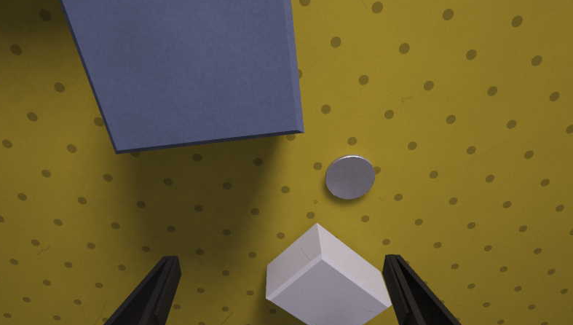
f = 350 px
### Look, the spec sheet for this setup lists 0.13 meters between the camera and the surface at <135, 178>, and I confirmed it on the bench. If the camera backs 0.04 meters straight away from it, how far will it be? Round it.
0.17 meters

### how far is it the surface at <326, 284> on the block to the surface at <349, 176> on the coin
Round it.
0.04 meters

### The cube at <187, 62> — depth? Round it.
0.07 meters

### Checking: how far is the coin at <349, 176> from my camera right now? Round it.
0.13 meters

